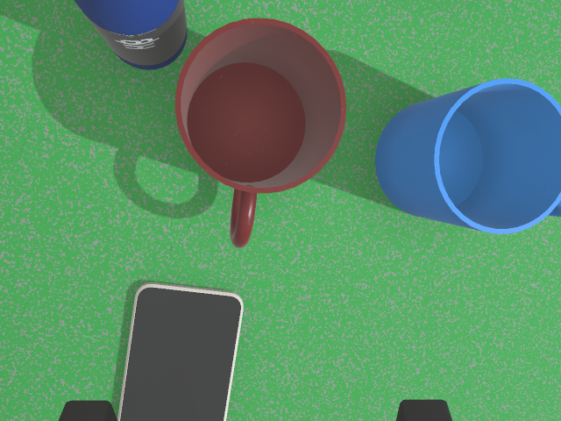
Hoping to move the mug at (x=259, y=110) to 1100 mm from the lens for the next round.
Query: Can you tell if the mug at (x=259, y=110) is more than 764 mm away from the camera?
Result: No
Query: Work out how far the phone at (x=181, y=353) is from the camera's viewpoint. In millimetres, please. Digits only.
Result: 338
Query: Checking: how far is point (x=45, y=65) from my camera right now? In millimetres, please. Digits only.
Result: 314
